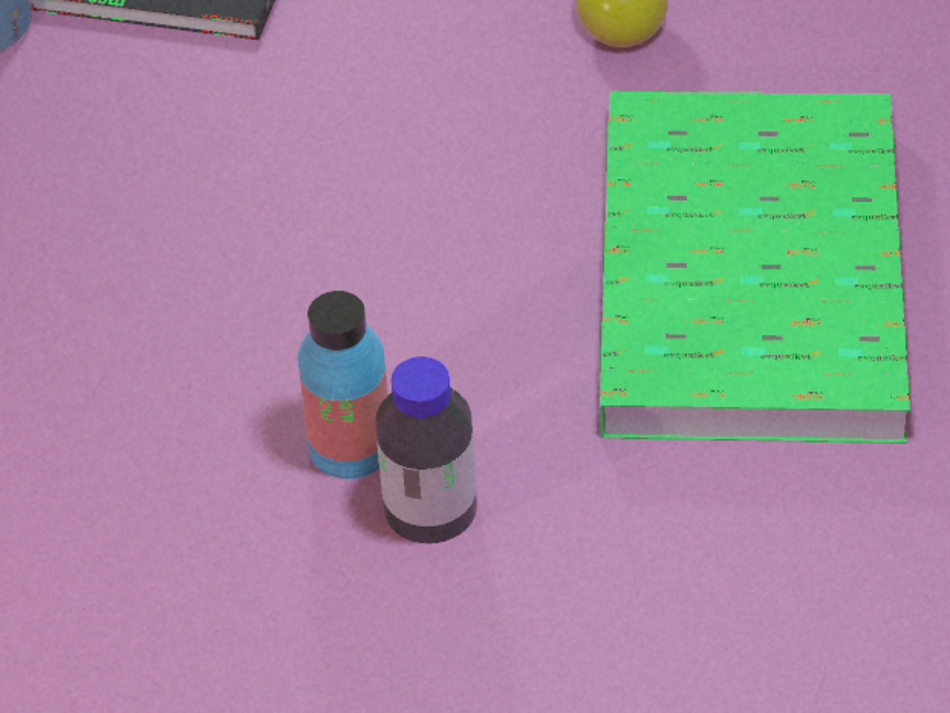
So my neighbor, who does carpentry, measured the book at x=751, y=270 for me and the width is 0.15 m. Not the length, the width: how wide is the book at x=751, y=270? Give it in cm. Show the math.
Physical span = 15.0 cm, as given
There's nothing to calculate: the width is 15.0 cm.
